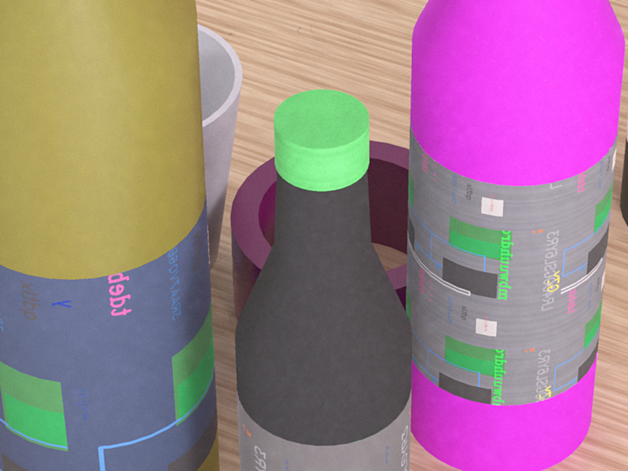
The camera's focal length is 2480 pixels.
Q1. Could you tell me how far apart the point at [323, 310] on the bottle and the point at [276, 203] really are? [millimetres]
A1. 38 mm

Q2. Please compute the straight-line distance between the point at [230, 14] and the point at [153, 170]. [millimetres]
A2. 402 mm

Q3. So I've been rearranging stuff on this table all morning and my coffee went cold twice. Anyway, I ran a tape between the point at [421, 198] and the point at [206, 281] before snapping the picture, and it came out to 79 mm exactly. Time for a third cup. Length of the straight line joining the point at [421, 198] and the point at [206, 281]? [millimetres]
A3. 79 mm

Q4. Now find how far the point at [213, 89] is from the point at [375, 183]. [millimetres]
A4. 73 mm

